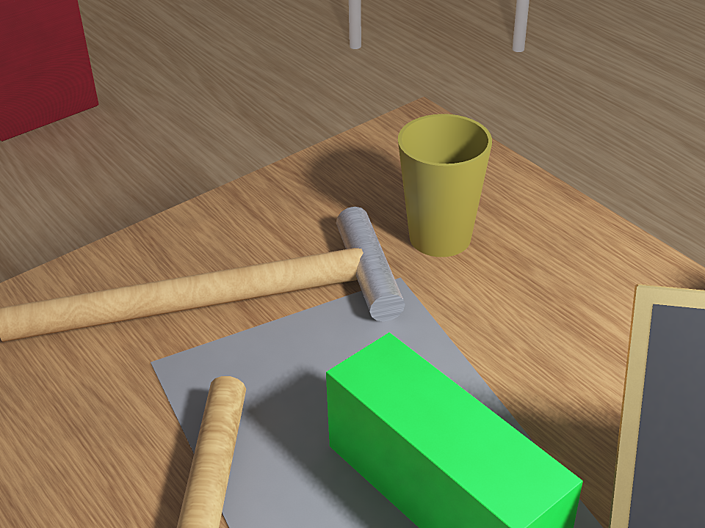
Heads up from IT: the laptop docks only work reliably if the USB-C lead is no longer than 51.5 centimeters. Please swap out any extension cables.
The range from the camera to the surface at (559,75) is 231.1 centimeters.
